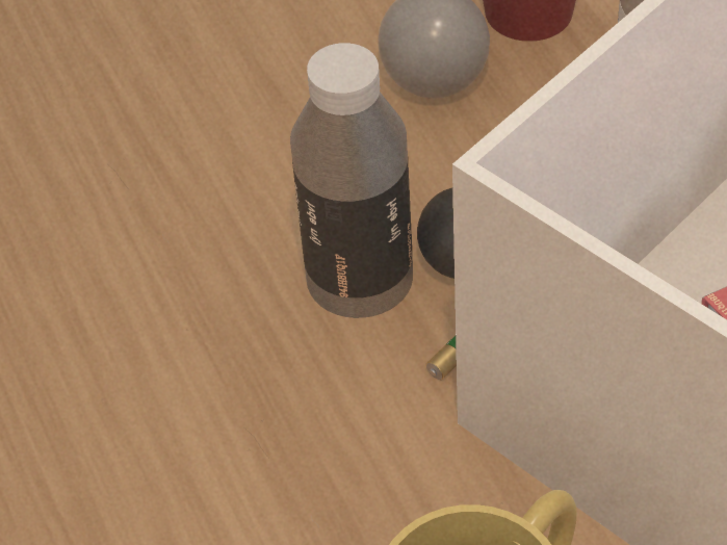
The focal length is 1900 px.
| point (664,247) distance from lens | 0.902 m |
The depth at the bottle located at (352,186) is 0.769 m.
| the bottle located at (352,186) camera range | 0.769 m |
